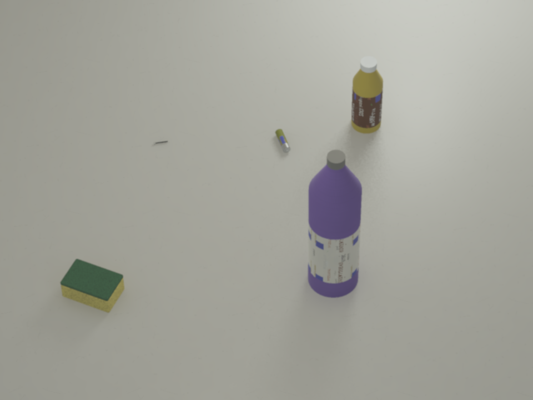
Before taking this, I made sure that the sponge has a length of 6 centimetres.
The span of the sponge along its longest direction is 6 centimetres.
